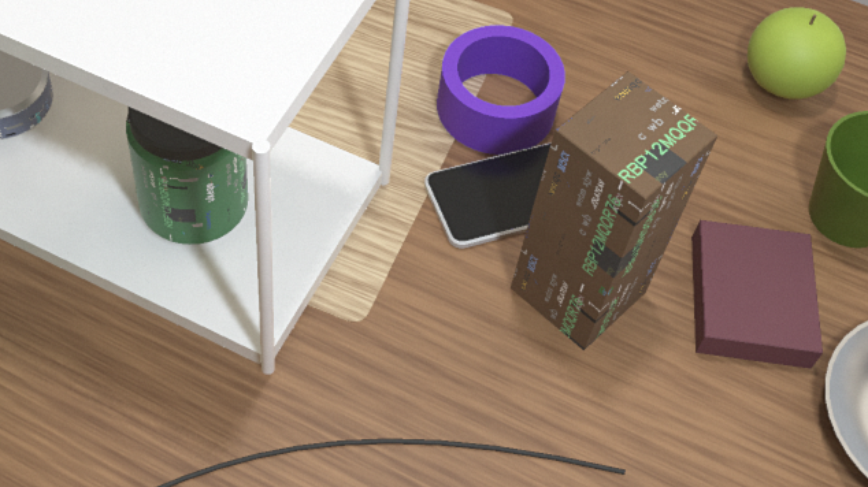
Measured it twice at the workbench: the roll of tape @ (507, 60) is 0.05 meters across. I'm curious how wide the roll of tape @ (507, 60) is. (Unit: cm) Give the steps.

Physical span: about 5.0 cm (as stated)
There's nothing to calculate: the width is 5.0 cm.
